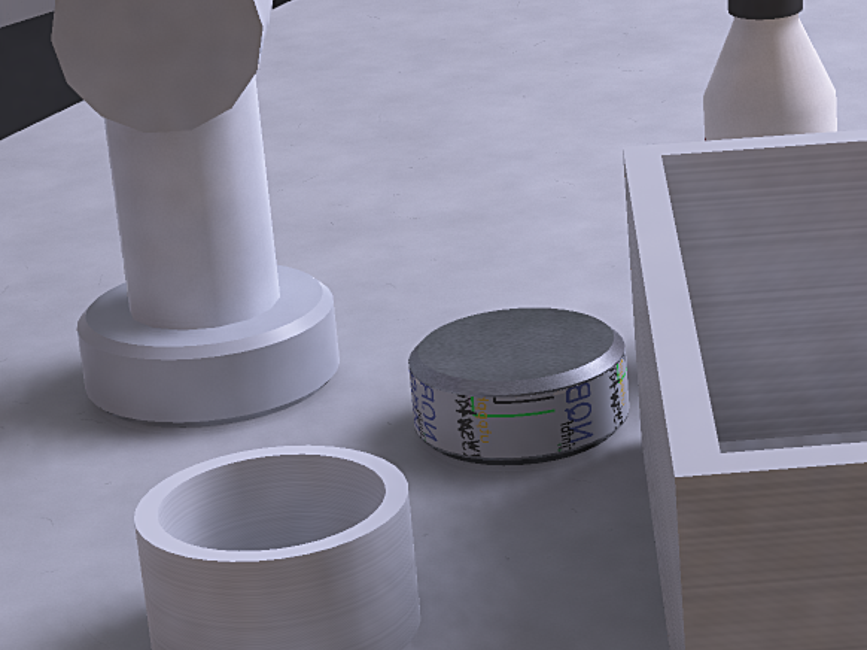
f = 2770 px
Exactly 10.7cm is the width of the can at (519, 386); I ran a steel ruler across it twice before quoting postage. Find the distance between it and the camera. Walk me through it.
True span = 10.7 cm (your figure)
Opposite edges: (411, 396), (626, 376)
Apparent span = √((626 − 411)² + (396 − 376)²) = 216 px
Distance from the camera = focal length × true span ÷ apparent span = 2770 × 10.7 ÷ 216 = 137.2 cm
